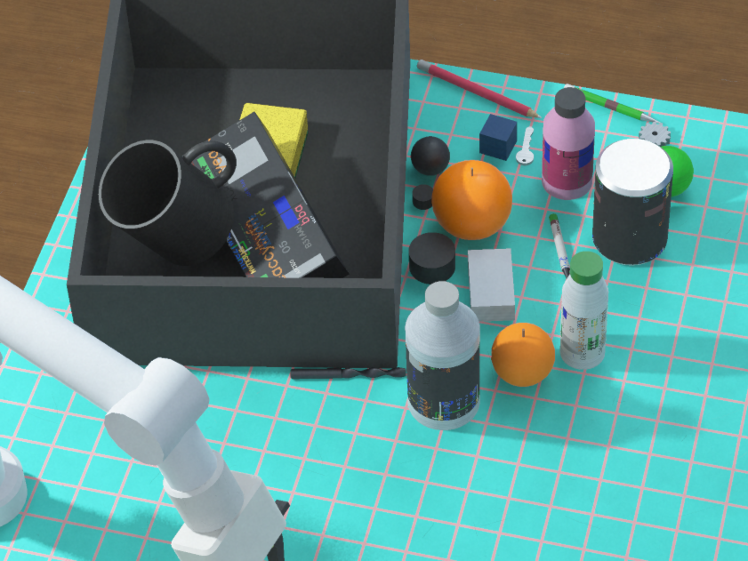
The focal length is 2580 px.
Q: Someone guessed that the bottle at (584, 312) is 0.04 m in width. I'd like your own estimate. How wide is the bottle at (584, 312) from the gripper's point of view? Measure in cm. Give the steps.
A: Distance from the camera: about 237.6 cm
Edge pixels: (561, 309), (606, 311)
Apparent size = sqrt((606 - 561)^2 + (311 - 309)^2) = 45 px
Actual size = distance from the camera * apparent size / focal length = 237.6 * 45 / 2580 = 4.1 cm
